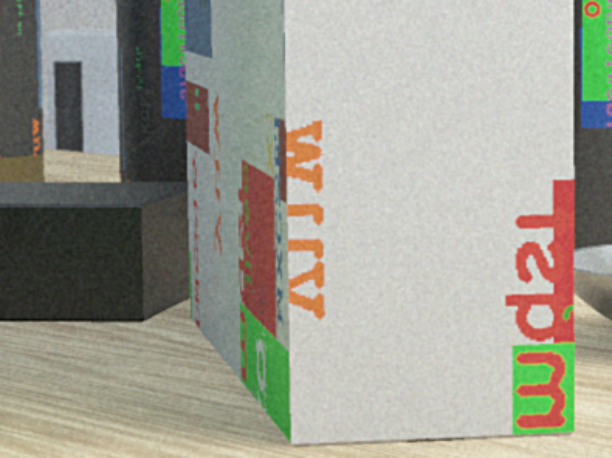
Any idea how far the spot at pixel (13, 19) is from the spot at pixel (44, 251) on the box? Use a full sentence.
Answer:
Measured in 3D, the distance from the spot at pixel (44, 251) on the box to the spot at pixel (13, 19) is 16.1 in.
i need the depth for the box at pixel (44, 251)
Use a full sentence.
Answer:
Seen from the camera, the box at pixel (44, 251) lies at a depth of 28.3 in.
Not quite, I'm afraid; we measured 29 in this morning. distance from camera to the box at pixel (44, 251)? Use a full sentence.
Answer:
The camera is separated from the box at pixel (44, 251) by 29 in.
